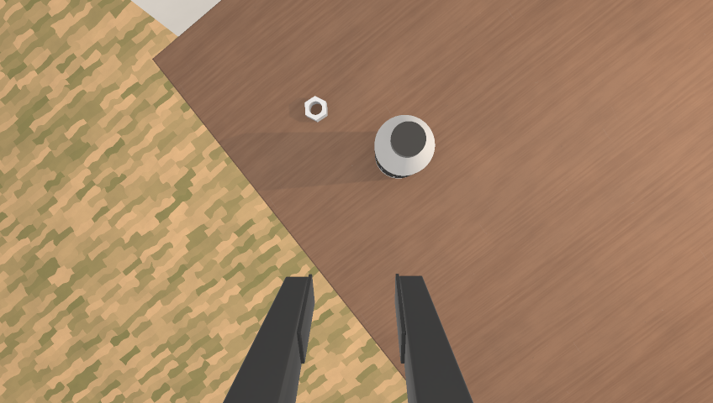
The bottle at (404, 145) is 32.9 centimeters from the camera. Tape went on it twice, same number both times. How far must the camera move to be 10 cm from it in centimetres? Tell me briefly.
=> That comes to 22.9 cm.
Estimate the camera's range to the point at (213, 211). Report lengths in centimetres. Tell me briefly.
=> The camera is 116.4 cm from the point at (213, 211).
